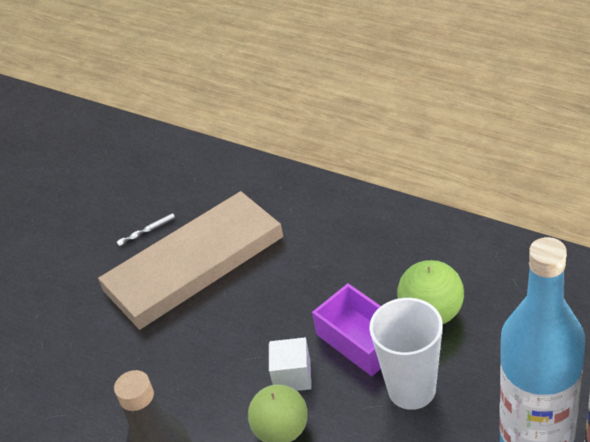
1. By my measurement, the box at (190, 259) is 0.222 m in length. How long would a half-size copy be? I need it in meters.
0.111 m.
